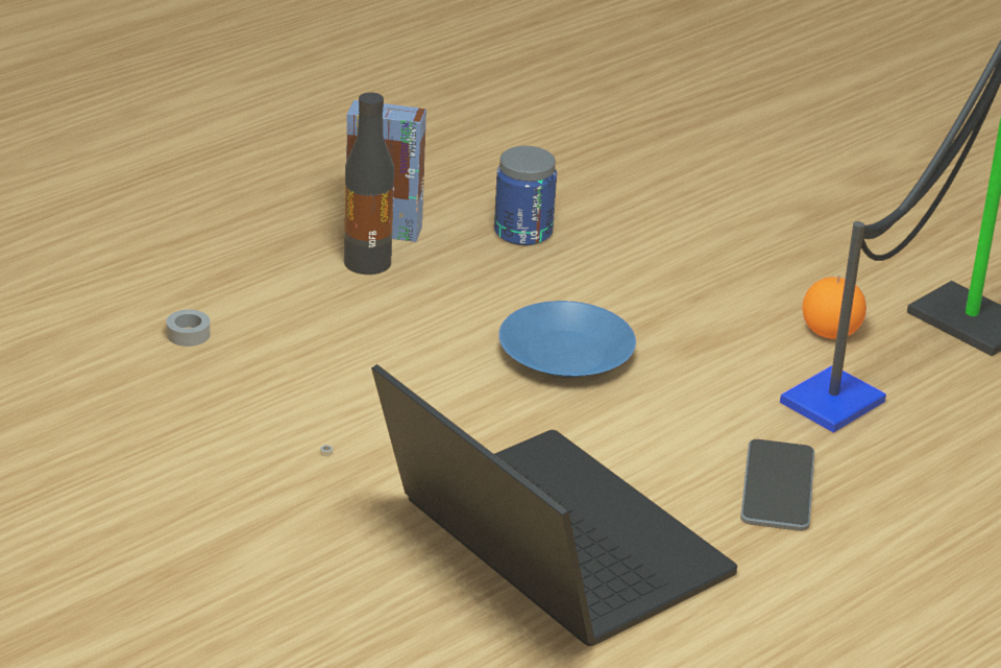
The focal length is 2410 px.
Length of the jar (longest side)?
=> About 0.4 ft.
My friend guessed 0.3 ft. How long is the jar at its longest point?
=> close to 0.4 ft
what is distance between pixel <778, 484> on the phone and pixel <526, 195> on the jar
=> Around 1.9 ft, point to point.
